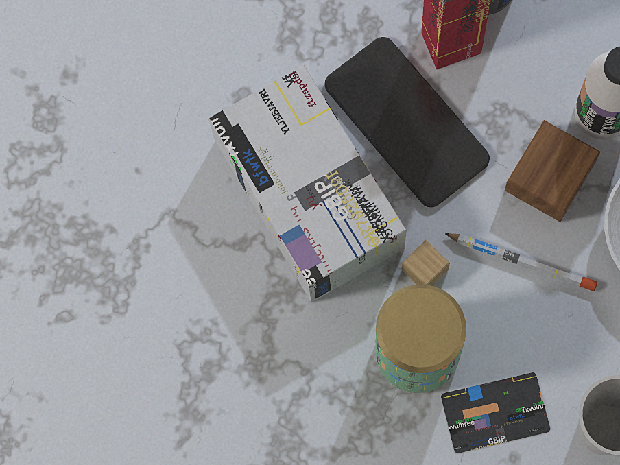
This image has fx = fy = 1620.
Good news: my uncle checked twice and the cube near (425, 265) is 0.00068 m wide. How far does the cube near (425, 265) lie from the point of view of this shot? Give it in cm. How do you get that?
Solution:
0.00068 m can't be right, so I'll go by the picture.
Physical size ≈ 3.3 cm
Edges: (412, 253), (438, 279)
Size in pixels = √((438 − 412)² + (279 − 253)²) = 37 px
Distance = focal length × physical size / size in pixels = 1620 × 3.3 / 37 = 144.5 cm
